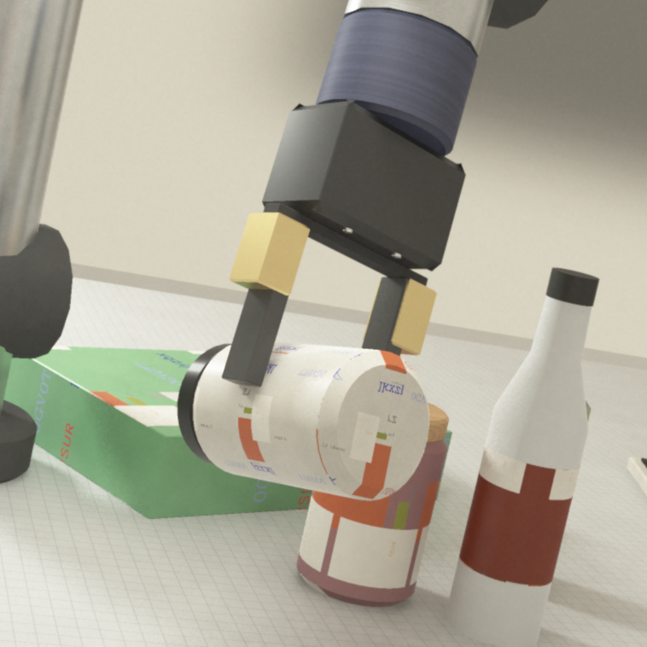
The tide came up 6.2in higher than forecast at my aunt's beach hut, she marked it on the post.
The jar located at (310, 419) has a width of 2.6in.
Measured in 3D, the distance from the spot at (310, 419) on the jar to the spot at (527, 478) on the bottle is 10.8in.
